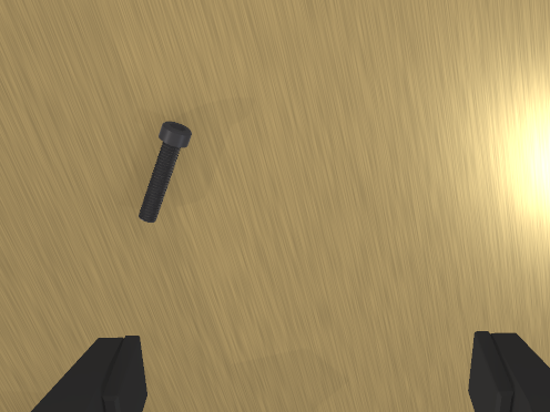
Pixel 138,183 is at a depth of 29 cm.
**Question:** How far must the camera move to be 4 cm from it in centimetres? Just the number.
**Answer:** 25

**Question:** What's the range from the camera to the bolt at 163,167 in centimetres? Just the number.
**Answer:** 27.9

